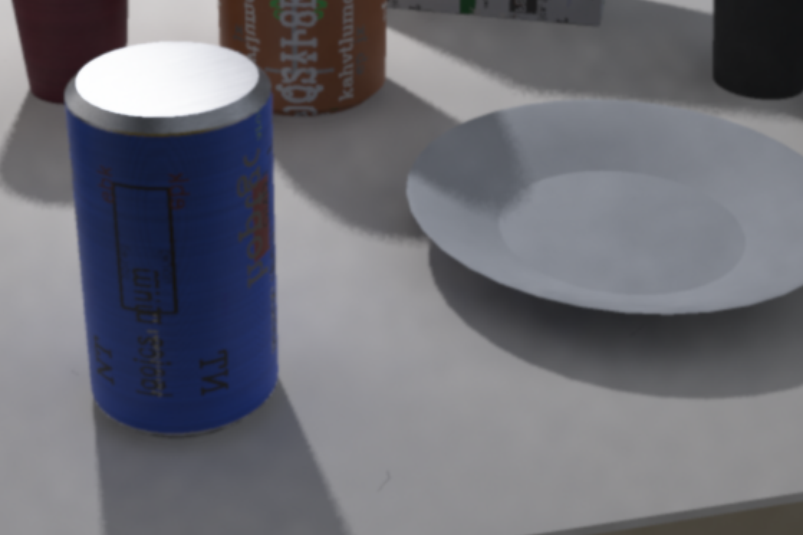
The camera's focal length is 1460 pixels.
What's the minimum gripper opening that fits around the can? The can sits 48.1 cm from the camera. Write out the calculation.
Distance from the camera ≈ 48.1 cm (given)
Edges: (78, 245), (275, 234)
Size in pixels = √((275 - 78)² + (245 - 234)²) = 197 px
Actual size = distance from the camera · size in pixels / focal length = 48.1 · 197 / 1460 = 6.5 cm
